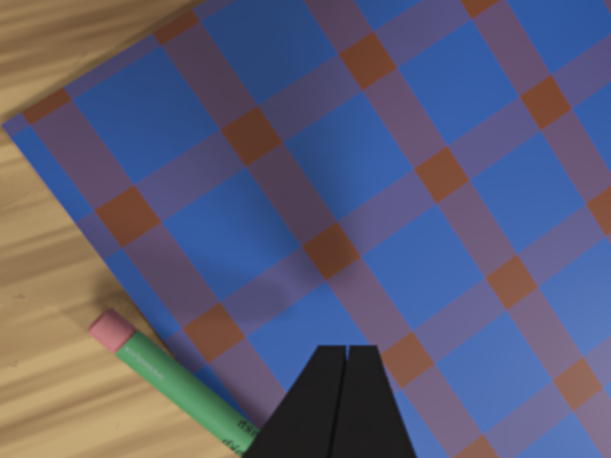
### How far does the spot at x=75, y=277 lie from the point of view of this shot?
In camera coordinates, the spot at x=75, y=277 has a depth of 0.17 m.

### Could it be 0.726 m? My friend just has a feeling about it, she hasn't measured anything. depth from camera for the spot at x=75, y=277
Along the camera's viewing axis, the spot at x=75, y=277 is 0.17 m out.

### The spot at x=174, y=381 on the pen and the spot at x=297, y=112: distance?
A straight line from the spot at x=174, y=381 on the pen to the spot at x=297, y=112 would be 0.077 m long.

